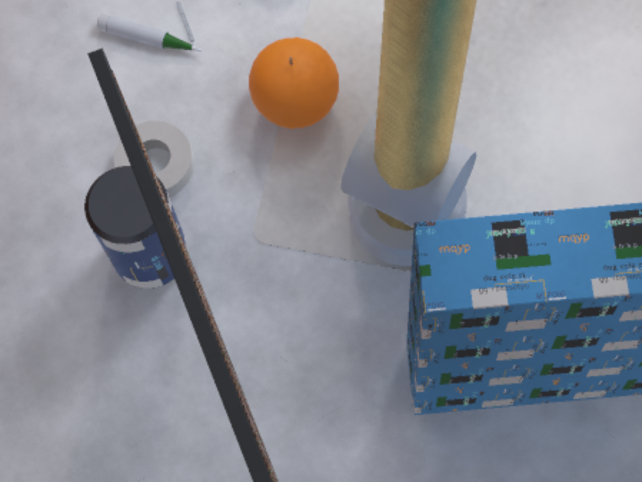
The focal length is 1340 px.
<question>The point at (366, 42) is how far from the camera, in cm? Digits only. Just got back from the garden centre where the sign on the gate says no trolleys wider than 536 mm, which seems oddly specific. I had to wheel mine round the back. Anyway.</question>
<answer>123.3</answer>
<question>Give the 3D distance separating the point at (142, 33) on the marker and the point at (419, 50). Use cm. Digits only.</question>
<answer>43.4</answer>
